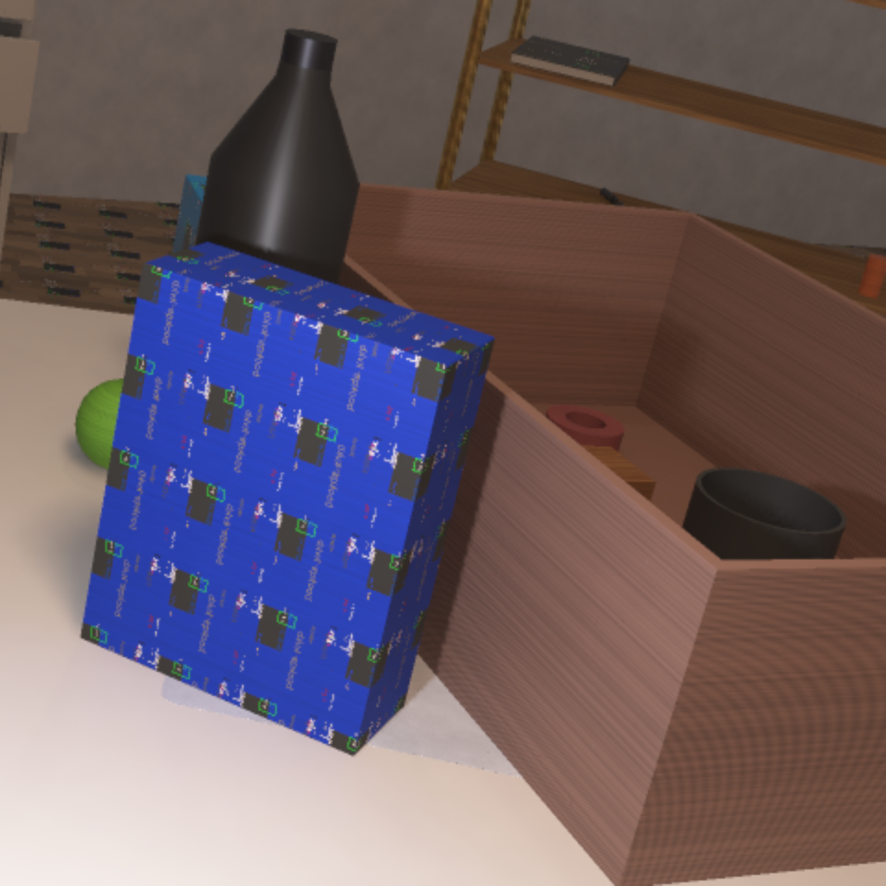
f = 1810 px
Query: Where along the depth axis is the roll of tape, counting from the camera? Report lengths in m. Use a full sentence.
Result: Relative to the camera, the roll of tape sits at a depth of 1.407m.
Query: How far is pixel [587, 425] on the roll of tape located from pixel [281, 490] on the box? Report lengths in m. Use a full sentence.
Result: Pixel [587, 425] on the roll of tape and pixel [281, 490] on the box are 0.569m apart.
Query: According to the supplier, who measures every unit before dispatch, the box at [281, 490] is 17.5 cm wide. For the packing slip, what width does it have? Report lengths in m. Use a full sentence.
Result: For the box at [281, 490], the width is 0.175m.
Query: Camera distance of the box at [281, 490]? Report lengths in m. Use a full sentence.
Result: The box at [281, 490] has a depth from the camera of 0.891m.
